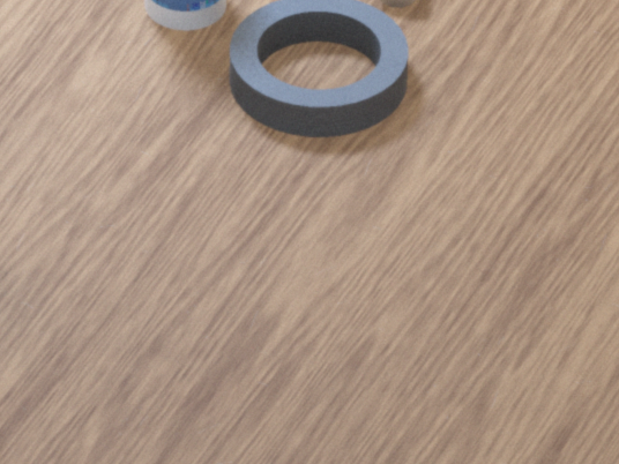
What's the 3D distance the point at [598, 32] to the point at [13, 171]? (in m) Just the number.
0.38
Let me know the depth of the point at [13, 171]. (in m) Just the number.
3.74
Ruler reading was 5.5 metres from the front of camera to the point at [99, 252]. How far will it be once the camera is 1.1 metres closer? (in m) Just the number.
4.4
